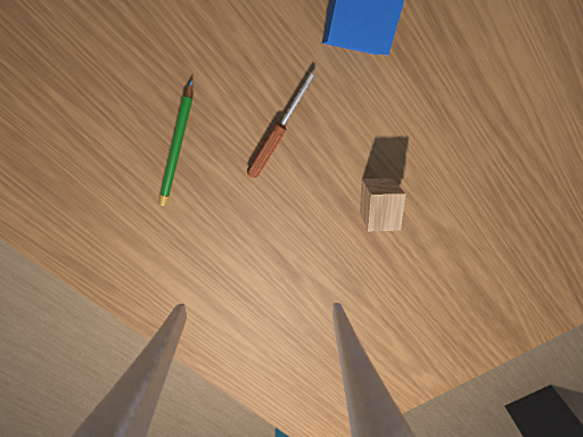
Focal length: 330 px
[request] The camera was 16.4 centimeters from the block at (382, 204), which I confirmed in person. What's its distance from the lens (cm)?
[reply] 16.4 centimeters
